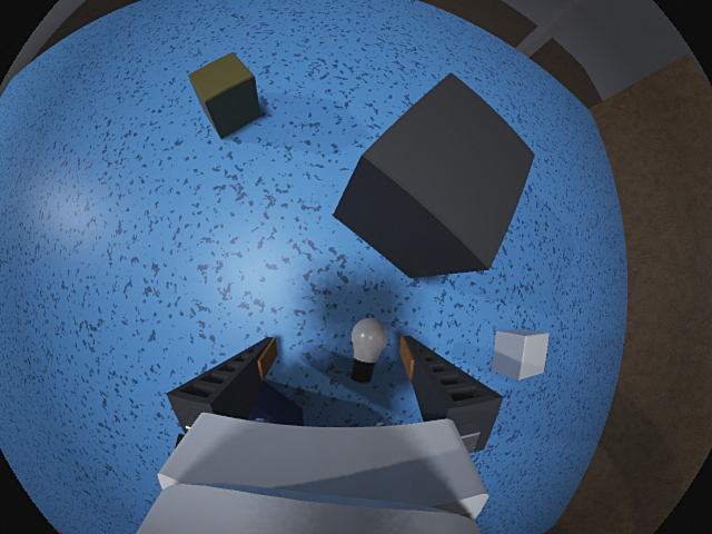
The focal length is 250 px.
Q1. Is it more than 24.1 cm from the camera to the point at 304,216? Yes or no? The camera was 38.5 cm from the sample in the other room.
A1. No.

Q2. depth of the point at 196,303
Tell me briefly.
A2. 13.7 cm.

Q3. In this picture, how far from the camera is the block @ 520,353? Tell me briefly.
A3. Close to 15.3 cm.

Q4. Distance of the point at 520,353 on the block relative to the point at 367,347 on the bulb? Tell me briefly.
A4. Roughly 12.1 cm in a straight line.

